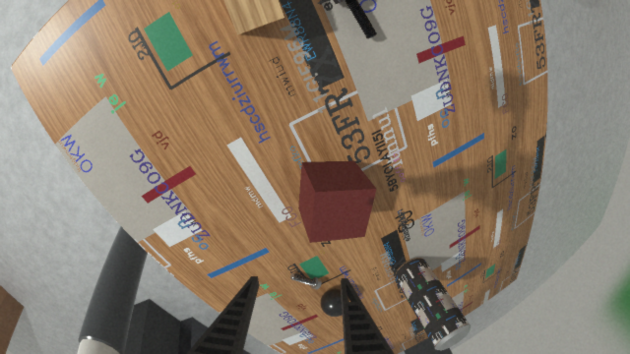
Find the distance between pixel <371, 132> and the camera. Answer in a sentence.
Pixel <371, 132> sits 25.8 centimeters from the camera.
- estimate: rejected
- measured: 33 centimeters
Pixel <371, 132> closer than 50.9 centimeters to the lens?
Yes
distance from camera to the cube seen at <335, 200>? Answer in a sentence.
The scene depth at the cube seen at <335, 200> is 28.2 centimeters.
